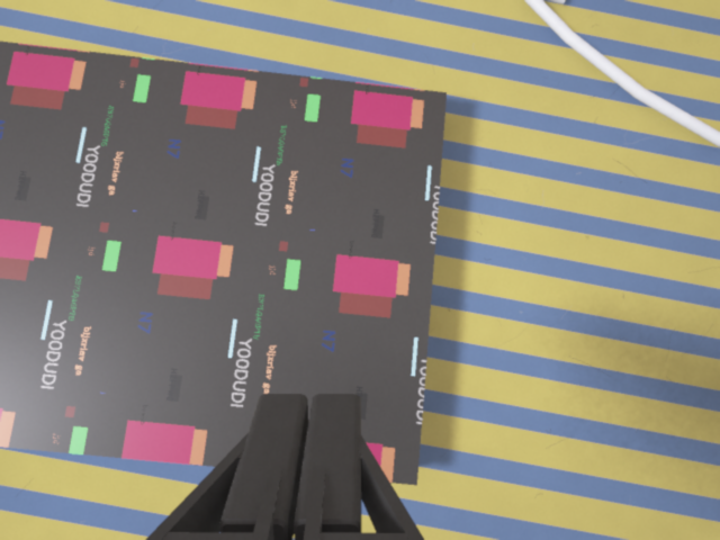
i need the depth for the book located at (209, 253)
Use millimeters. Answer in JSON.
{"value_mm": 201}
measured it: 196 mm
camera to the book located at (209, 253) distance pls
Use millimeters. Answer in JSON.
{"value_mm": 196}
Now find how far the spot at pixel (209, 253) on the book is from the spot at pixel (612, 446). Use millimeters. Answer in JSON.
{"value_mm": 180}
